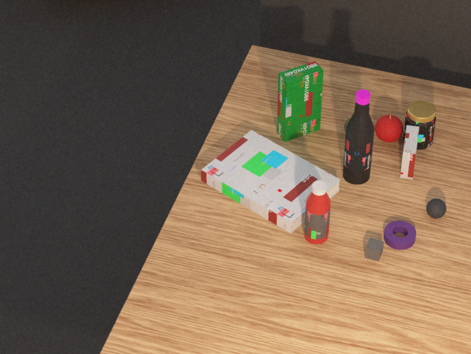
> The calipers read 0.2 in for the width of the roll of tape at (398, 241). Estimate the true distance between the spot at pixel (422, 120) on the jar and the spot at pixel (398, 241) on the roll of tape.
It's about 1 ft.
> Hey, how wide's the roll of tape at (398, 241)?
0.2 in can't be right. It looks like about 0.2 ft.
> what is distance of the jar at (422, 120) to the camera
It's roughly 9.7 ft from the lens.
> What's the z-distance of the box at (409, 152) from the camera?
9.5 ft from the camera.
